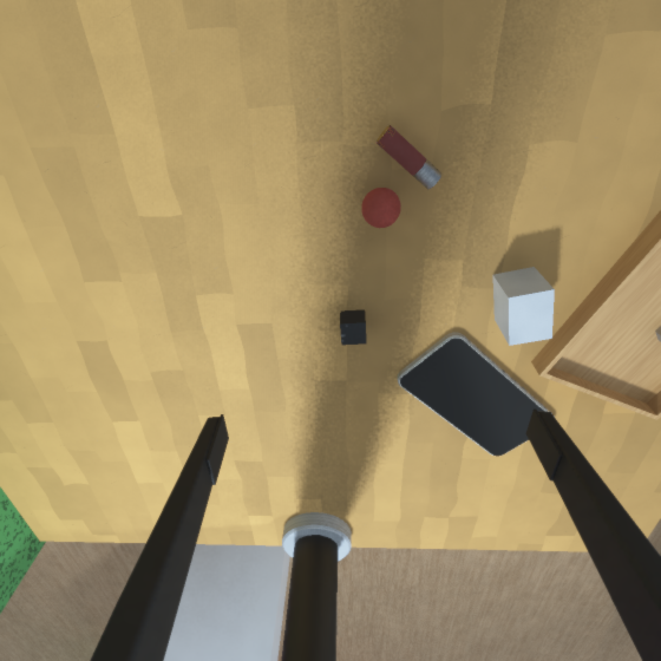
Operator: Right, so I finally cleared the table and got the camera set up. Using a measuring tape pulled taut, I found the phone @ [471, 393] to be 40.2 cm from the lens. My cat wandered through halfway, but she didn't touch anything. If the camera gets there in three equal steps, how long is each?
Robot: 13.4 cm.
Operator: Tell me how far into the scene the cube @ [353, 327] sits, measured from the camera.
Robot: 35 cm.
